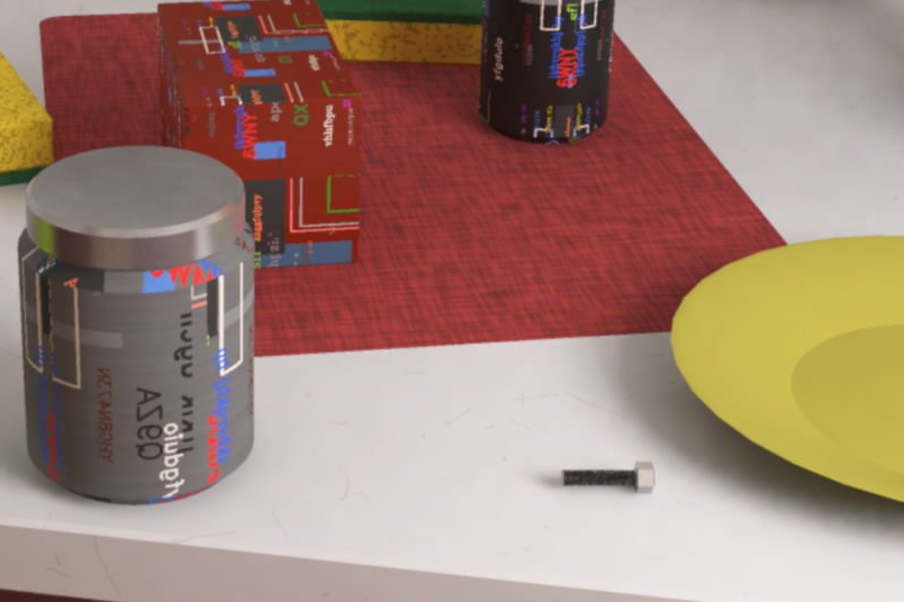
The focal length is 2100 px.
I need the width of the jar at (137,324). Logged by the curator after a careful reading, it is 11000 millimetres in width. Roughly 76 millimetres. The 11000 millimetres figure must have the wrong number or unit.
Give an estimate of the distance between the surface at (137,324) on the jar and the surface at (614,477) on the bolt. 173 millimetres
